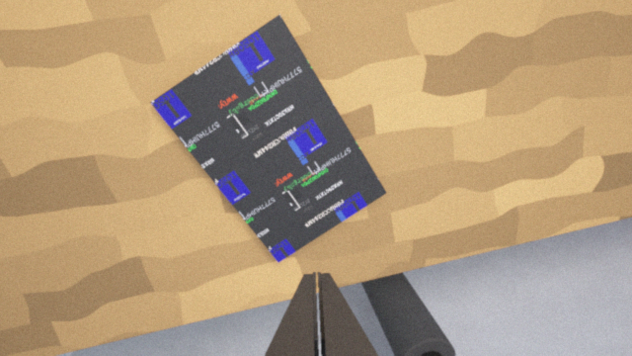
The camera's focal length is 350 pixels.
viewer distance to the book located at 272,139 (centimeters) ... 41.6
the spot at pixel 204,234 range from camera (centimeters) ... 45
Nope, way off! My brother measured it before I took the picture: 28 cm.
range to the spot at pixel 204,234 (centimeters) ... 28
